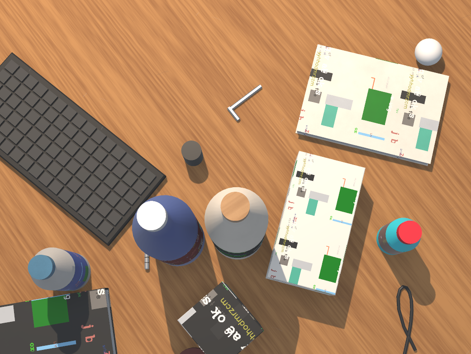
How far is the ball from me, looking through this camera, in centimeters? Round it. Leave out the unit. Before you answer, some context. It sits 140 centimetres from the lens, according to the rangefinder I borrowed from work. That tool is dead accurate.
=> 140
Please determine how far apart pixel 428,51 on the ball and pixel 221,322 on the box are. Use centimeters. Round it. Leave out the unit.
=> 71
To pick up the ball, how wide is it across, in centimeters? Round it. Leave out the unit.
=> 5
